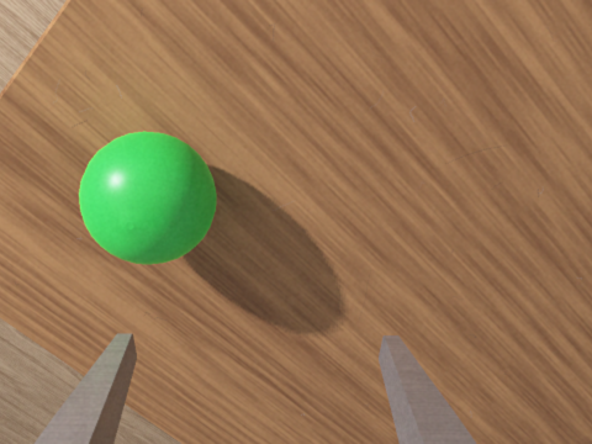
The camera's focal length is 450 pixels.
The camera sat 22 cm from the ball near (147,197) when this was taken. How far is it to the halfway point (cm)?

11 cm

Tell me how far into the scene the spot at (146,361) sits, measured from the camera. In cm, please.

about 35.3 cm

